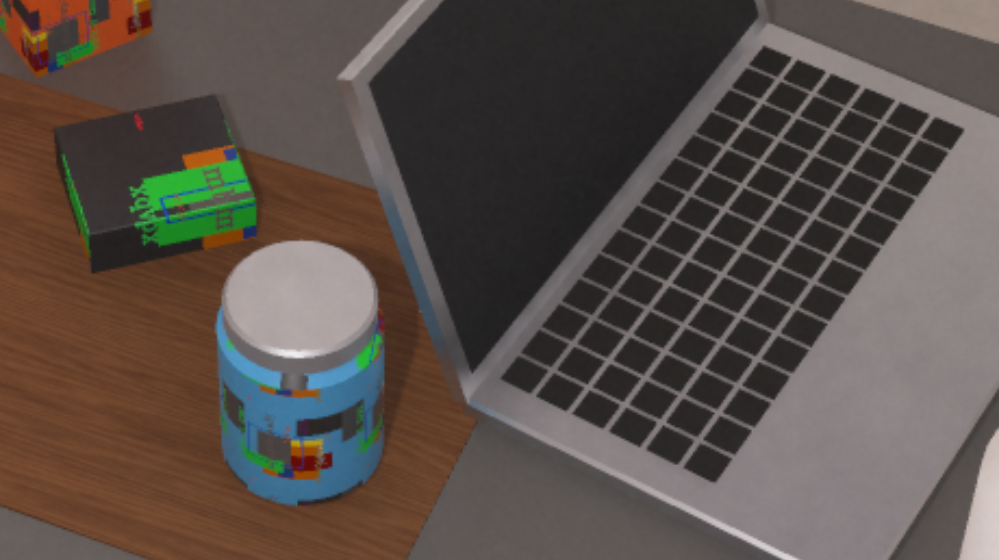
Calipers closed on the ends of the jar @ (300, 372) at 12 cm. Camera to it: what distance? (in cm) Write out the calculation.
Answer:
Real size ≈ 12.0 cm (from the question)
Opposite edges: (300, 242), (300, 504)
Size in the image = 504 - 242 = 262 px
Focal length ≈ 3040 px
Depth = focal length * real size / size in the image = 3040 * 12.0 / 262 = 139.2 cm
